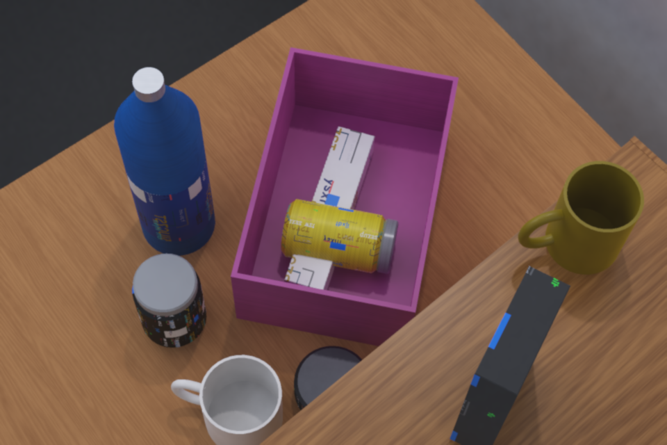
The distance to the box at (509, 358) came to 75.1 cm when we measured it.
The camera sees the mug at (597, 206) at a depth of 94.9 cm.
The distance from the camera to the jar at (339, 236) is 114.8 cm.
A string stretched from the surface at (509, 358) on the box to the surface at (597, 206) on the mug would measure 24.1 cm.
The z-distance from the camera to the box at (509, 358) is 75.1 cm.
